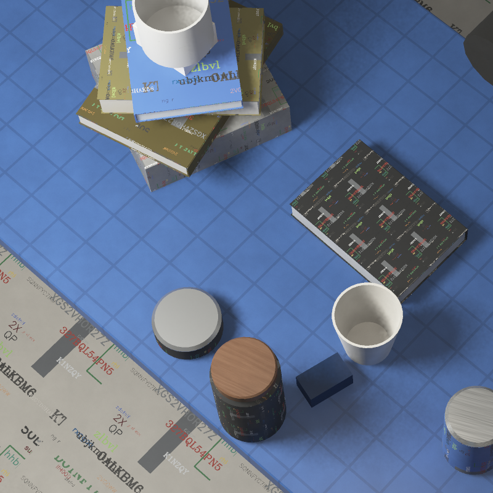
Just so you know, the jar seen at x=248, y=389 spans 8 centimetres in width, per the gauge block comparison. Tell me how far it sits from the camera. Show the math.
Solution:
Actual size = 8.0 cm (given)
Endpoints: (213, 394), (282, 384)
Apparent size = √((282 - 213)² + (394 - 384)²) = 70 px
Focal length ≈ 1760 px
Distance from the camera = focal length × actual size / apparent size = 1760 × 8.0 / 70 = 201.1 cm
